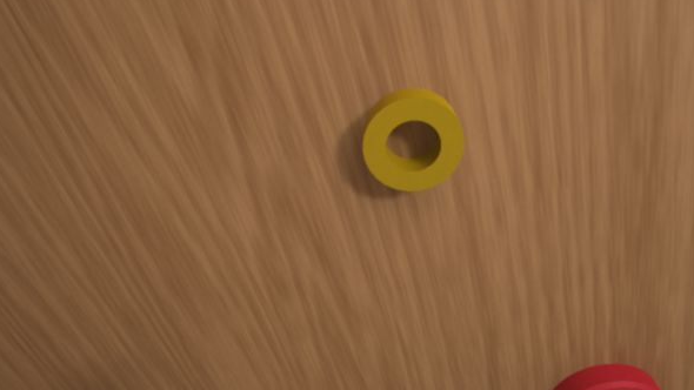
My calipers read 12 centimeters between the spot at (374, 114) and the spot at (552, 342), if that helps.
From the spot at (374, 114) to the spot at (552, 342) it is 12 centimeters.
